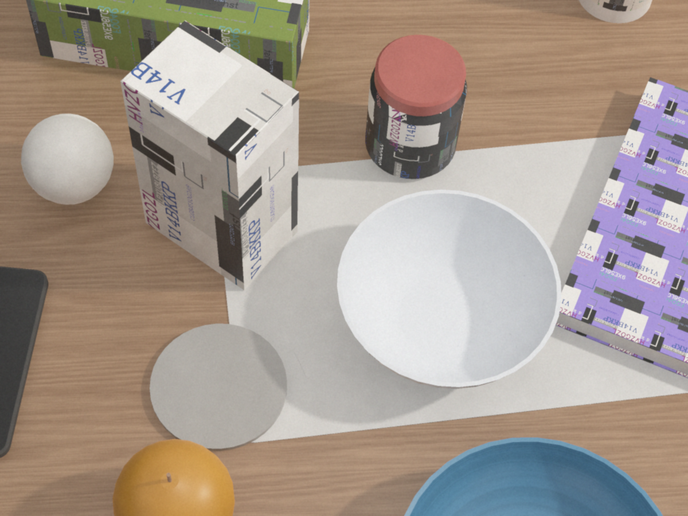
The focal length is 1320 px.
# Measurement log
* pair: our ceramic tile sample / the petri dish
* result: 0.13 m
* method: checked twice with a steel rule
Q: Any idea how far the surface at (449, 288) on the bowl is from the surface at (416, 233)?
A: roughly 0.047 m
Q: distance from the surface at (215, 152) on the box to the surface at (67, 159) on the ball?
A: roughly 0.165 m
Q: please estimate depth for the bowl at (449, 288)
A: roughly 0.96 m
